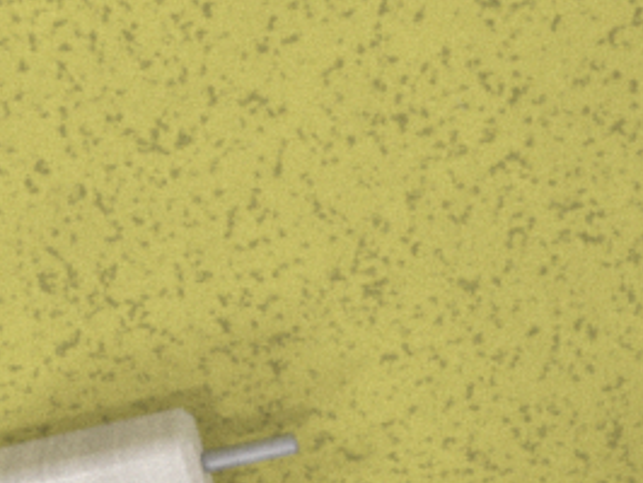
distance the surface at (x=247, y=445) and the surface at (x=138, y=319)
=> Approx. 32 millimeters
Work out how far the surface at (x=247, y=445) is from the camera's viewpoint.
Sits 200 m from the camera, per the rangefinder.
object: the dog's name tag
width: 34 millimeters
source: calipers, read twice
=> Roughly 204 millimeters. The 200 m figure must have the wrong number or unit.
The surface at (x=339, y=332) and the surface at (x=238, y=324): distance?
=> Approx. 20 millimeters
